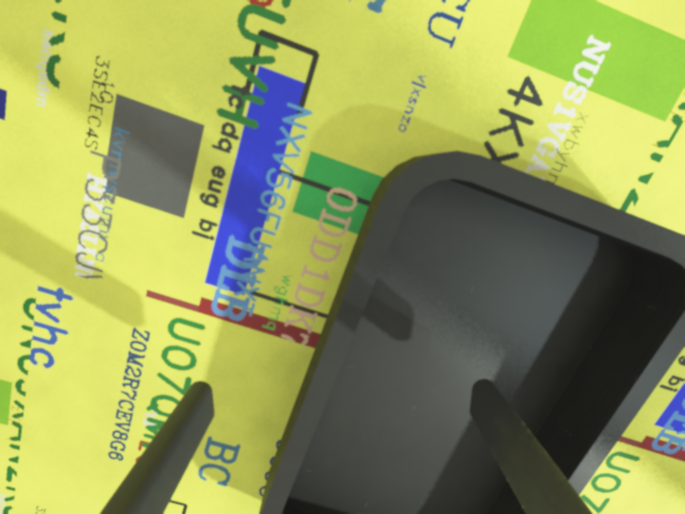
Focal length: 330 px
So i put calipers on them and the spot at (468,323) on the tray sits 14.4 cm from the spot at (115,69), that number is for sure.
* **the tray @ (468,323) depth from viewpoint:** 12.1 cm
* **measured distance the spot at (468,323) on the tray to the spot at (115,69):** 14.4 cm
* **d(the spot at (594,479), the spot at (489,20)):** 18.7 cm
